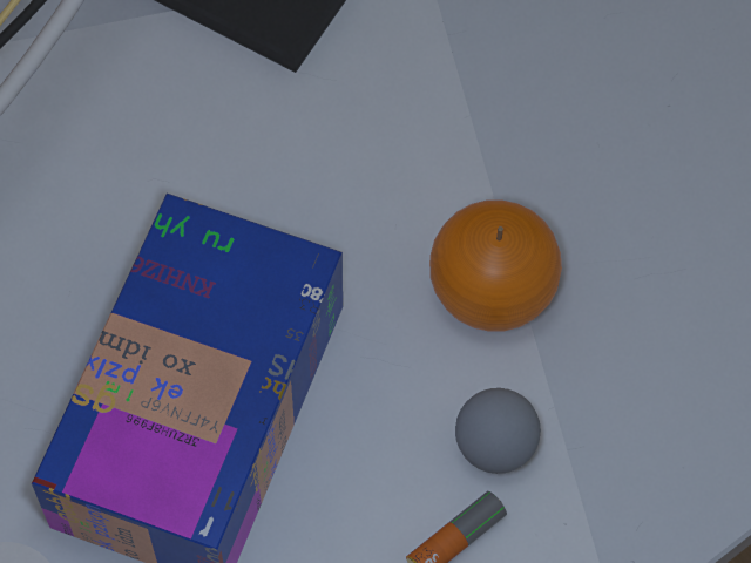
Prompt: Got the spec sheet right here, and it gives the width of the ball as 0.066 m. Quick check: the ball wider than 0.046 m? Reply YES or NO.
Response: YES

